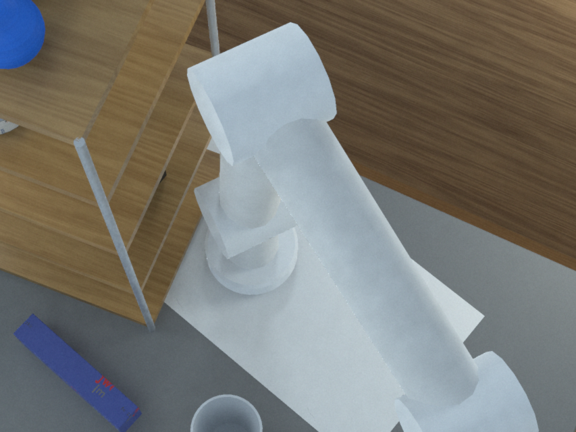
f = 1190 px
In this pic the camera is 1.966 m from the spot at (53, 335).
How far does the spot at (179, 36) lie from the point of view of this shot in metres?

The camera is 1.555 m from the spot at (179, 36).

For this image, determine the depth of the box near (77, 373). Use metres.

It's 1.944 m away.

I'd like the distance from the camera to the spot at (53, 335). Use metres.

It's 1.966 m, as stated.

